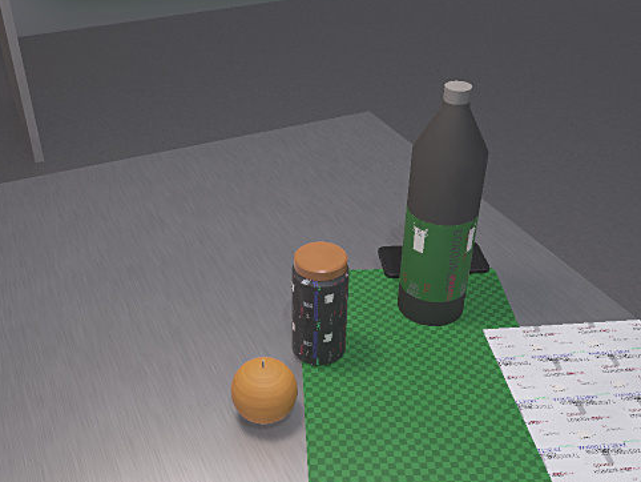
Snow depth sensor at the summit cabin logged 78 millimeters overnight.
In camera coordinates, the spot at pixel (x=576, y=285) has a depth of 1071 millimeters.
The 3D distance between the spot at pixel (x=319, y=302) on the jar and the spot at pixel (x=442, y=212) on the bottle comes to 180 millimeters.
